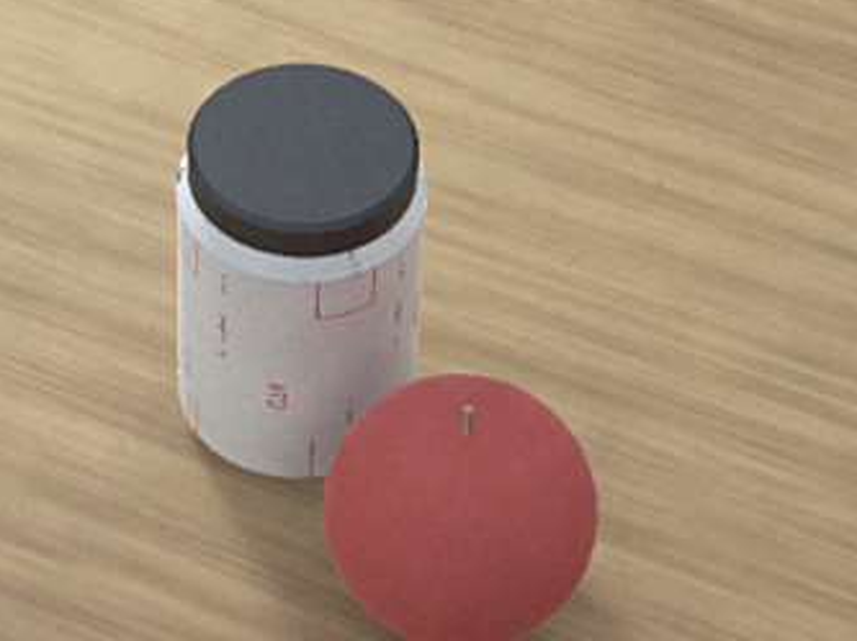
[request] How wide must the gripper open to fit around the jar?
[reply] 72 mm
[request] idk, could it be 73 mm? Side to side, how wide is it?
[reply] 72 mm
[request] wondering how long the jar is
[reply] 130 mm
